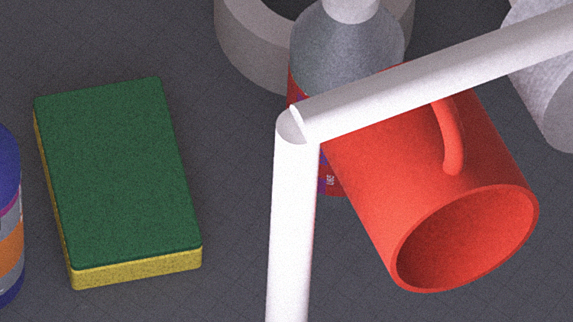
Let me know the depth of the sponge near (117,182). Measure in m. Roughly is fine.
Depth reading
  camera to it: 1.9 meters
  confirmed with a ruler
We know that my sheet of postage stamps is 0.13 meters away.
Depth: 1.9 meters.
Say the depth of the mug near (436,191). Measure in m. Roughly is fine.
That's 1.6 meters.
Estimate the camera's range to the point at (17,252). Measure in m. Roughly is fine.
Depth: 1.9 meters.
